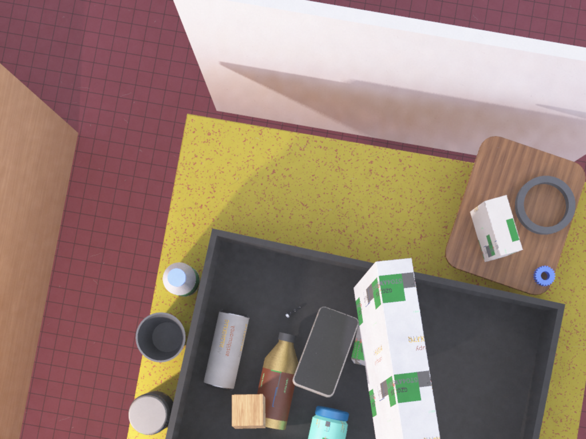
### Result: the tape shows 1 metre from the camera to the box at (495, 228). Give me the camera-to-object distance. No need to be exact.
1 metre

